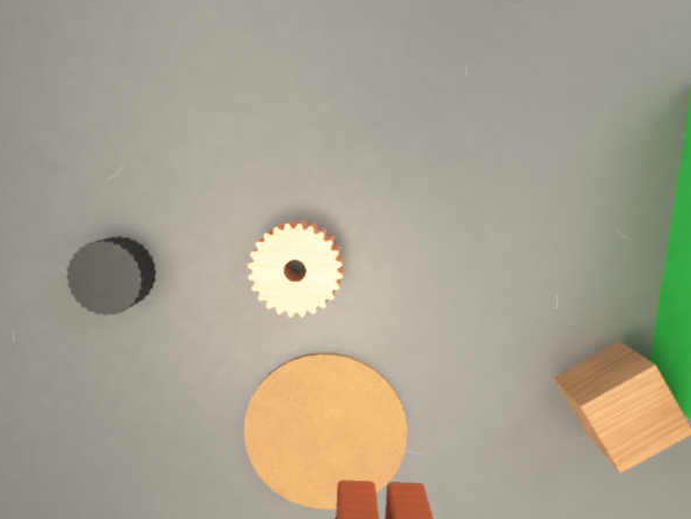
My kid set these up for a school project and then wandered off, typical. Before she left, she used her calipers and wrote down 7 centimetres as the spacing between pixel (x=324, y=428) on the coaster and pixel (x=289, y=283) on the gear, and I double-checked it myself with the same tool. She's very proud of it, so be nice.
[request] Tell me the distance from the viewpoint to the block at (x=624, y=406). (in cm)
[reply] about 22 centimetres
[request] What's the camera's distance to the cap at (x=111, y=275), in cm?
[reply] about 23 centimetres
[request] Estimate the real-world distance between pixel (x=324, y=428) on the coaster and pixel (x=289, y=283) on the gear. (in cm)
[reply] 7 centimetres
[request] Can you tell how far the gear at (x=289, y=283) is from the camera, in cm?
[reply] about 23 centimetres
